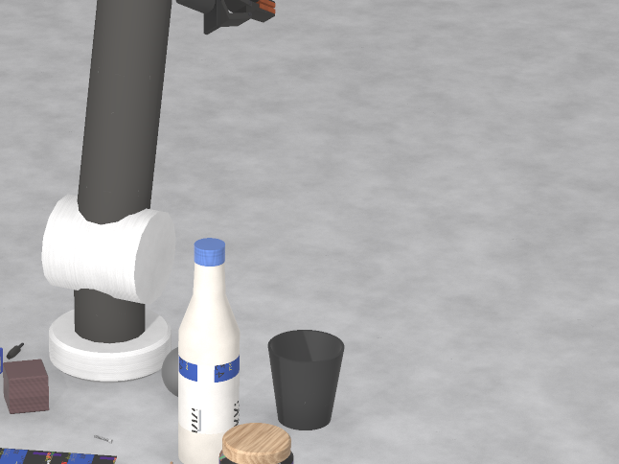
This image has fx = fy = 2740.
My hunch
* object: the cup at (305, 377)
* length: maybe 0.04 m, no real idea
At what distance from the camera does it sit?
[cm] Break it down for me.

Real span ≈ 10.5 cm
Edges: (306, 330), (306, 429)
Span in the image = 429 − 330 = 99 px
Distance = focal length × real span / span in the image = 2740 × 10.5 / 99 = 290.6 cm
